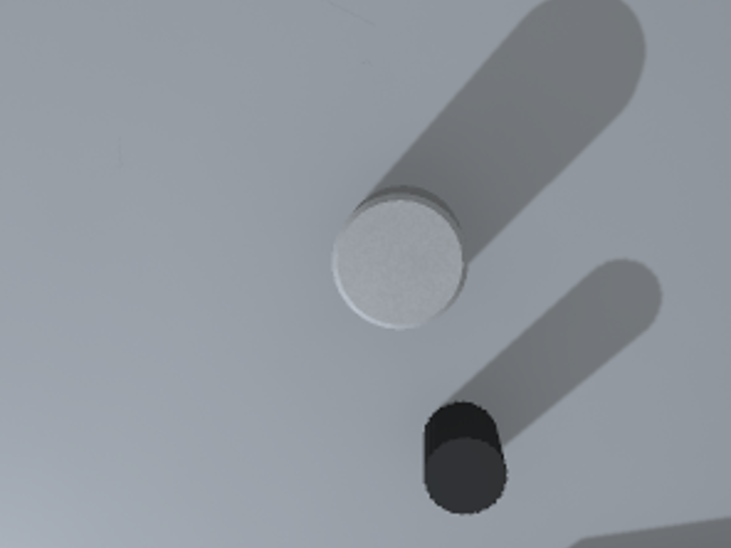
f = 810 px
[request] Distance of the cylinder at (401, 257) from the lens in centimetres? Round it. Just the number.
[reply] 15
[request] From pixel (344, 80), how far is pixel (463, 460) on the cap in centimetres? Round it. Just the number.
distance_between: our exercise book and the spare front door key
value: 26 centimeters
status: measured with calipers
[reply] 8
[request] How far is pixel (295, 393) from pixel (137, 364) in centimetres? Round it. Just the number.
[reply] 4
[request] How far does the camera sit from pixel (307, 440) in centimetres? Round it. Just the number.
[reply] 19
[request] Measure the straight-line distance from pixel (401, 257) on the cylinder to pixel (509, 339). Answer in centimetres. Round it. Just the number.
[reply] 4
